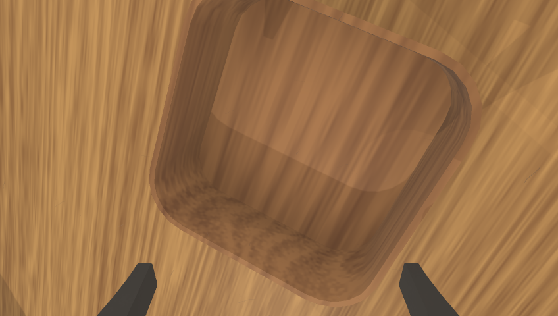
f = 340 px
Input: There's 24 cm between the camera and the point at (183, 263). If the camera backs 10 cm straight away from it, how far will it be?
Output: 34 cm
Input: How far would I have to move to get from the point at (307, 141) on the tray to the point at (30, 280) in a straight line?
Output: 29.9 cm
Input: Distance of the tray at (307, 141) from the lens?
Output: 18 cm
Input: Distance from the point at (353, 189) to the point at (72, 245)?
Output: 23.4 cm
